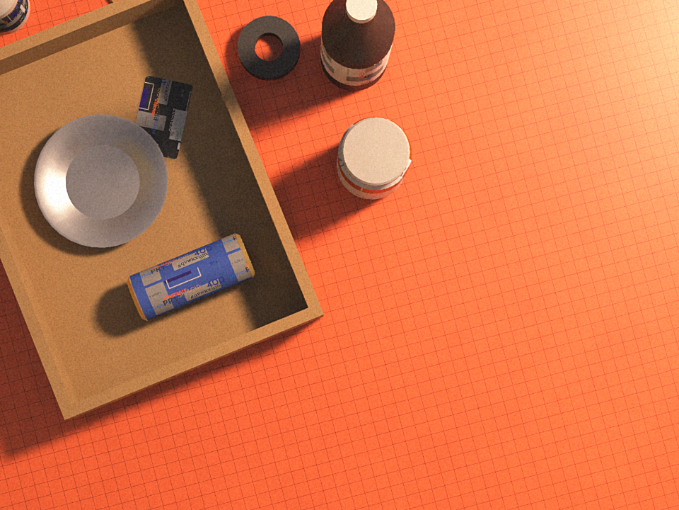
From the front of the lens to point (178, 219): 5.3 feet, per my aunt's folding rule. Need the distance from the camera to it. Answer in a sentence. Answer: That's 5.3 feet.
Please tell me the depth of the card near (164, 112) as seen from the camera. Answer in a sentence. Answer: That's 5.3 feet.
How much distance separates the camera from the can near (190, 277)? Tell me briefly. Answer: 5.2 feet from the camera.
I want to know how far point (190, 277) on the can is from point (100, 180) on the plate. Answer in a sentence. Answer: I get 0.4 feet.
